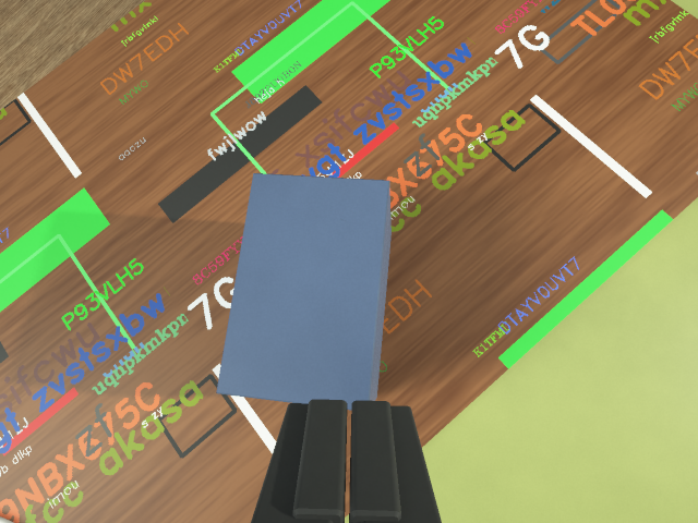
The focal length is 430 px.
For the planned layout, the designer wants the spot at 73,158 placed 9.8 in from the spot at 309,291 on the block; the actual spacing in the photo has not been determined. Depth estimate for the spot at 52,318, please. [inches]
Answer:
9.5
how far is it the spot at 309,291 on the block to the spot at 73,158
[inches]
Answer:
8
